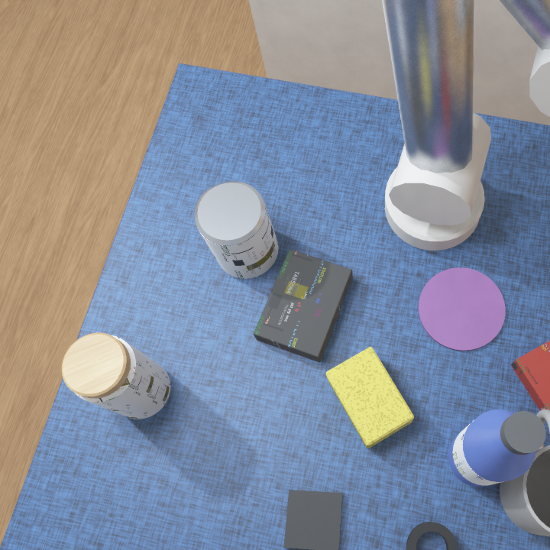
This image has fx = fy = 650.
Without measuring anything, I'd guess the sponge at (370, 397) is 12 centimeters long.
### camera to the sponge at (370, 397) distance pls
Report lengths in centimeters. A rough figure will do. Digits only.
67

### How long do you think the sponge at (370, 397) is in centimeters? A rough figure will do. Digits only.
9

